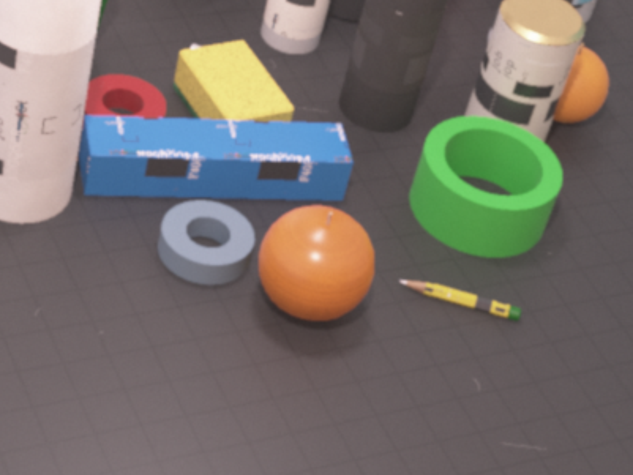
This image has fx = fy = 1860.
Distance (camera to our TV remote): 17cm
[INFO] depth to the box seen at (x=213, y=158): 133cm
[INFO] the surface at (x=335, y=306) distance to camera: 125cm
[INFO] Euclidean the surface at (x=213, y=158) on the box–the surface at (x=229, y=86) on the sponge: 9cm
